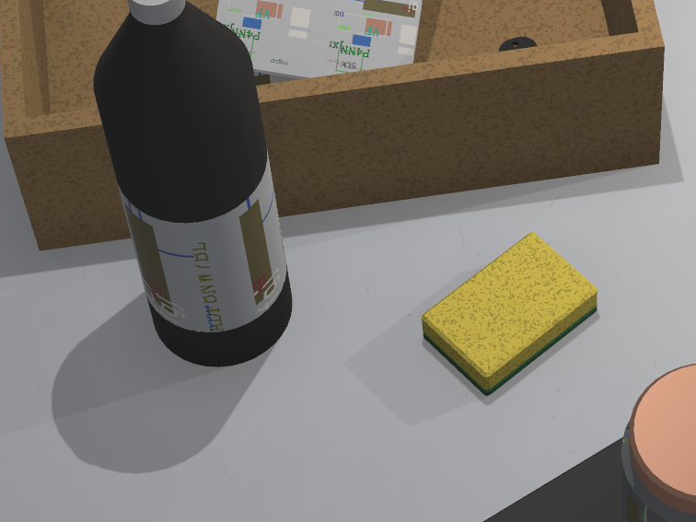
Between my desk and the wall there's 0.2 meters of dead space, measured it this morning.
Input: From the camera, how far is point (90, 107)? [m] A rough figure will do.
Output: 1.7
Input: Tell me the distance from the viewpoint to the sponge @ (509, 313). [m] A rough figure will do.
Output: 1.5
